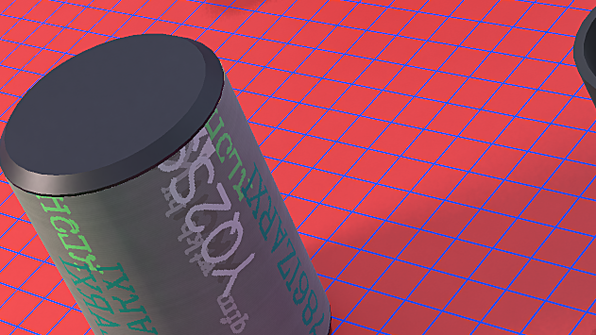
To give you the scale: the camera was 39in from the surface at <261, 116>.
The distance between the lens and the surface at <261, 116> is 39in.
